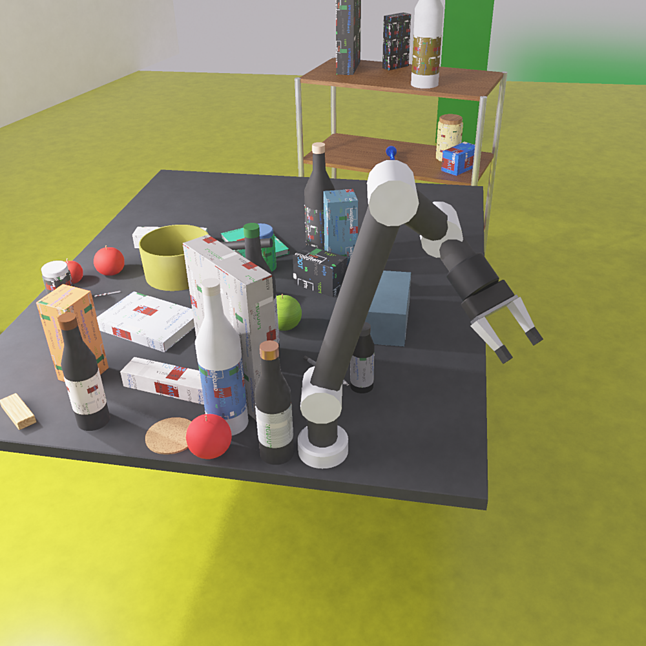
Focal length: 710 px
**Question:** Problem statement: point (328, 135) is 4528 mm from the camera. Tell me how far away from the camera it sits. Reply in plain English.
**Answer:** It's 4528 mm away.

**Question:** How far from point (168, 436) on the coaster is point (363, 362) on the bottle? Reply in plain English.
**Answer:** 383 mm

